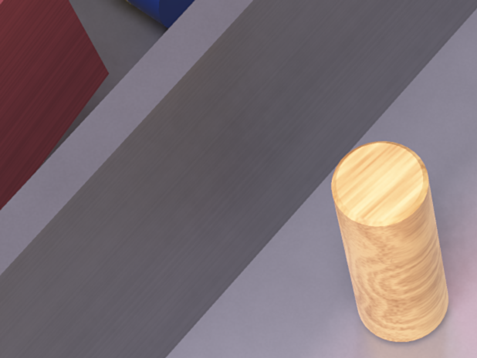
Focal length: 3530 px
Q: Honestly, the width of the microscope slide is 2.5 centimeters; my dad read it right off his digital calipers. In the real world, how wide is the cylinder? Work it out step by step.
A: Depth: about 102.9 cm
Edge pixels: (345, 250), (437, 232)
Size in pixels = sqrt((437 - 345)^2 + (250 - 232)^2) = 94 px
True size = depth * size in pixels / focal length = 102.9 * 94 / 3530 = 2.7 cm
